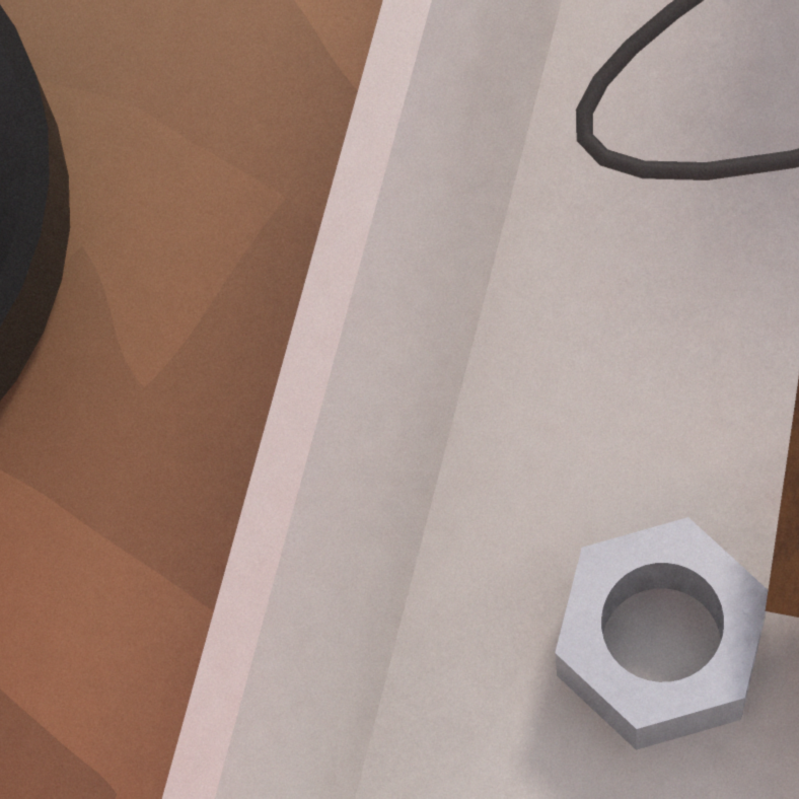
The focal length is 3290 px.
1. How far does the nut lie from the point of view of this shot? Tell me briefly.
Depth: 660 mm.
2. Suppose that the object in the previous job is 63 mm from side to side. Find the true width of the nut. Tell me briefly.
39 mm wide.
